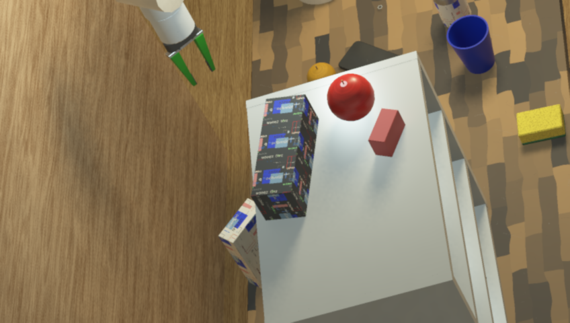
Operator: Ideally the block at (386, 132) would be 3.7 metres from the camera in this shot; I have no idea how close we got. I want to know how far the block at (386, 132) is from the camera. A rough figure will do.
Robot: 3.2 metres
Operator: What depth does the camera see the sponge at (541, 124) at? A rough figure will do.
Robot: 3.7 metres
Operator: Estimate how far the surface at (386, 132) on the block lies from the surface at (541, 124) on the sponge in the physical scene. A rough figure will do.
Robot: 0.6 metres
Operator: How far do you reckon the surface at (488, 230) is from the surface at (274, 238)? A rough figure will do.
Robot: 0.6 metres
